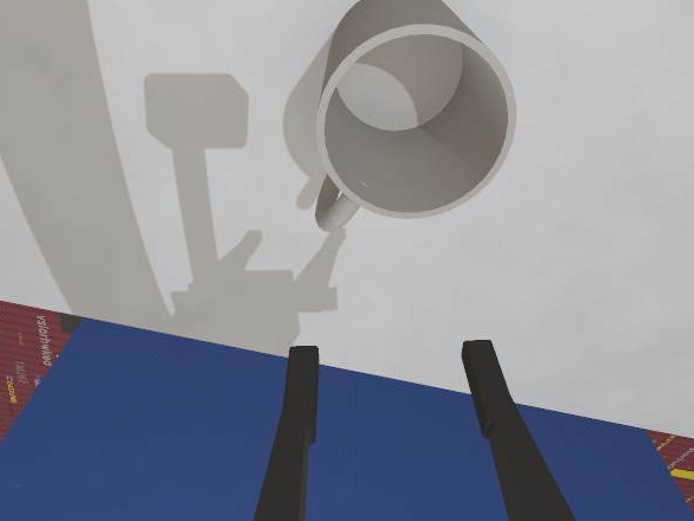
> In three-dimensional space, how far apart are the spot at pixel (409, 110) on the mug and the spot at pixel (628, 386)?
31.5 centimetres
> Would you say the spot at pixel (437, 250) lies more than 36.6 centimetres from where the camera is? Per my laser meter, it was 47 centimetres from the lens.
Yes
